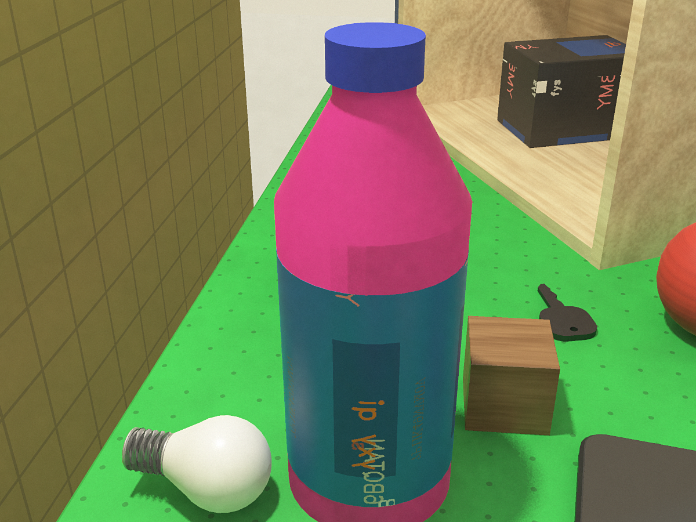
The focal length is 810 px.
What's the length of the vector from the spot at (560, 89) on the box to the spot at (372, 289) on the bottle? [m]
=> The distance from the spot at (560, 89) on the box to the spot at (372, 289) on the bottle is 0.39 m.
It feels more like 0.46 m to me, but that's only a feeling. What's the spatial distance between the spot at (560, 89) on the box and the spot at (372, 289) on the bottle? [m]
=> Between the spot at (560, 89) on the box and the spot at (372, 289) on the bottle, the distance is 0.39 m.
